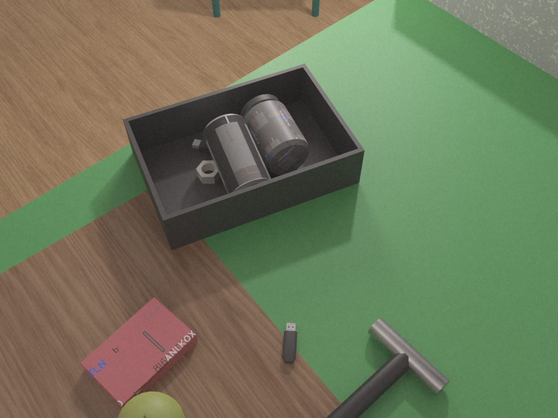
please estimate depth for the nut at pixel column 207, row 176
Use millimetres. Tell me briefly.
The nut at pixel column 207, row 176 sits about 925 mm away.
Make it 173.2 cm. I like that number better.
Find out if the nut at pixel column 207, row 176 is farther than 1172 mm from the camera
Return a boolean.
false
